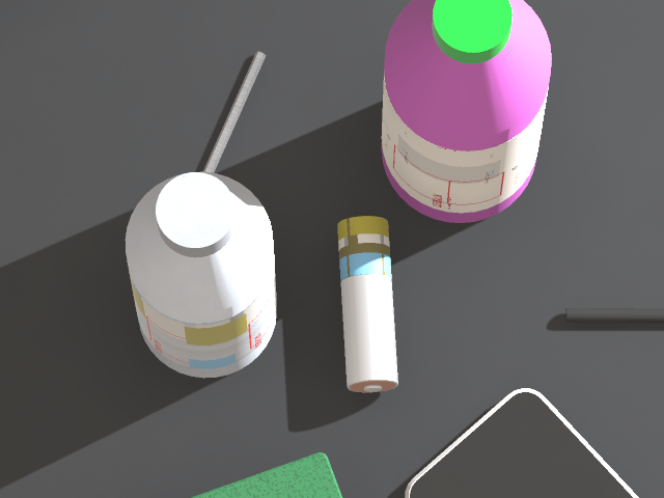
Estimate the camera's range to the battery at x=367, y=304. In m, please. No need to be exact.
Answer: 1.6 m.
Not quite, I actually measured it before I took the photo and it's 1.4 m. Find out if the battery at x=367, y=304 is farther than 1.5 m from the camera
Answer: No.
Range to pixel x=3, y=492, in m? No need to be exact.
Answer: 1.4 m.
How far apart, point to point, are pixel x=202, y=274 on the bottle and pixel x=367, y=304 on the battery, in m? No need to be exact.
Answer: 0.1 m.
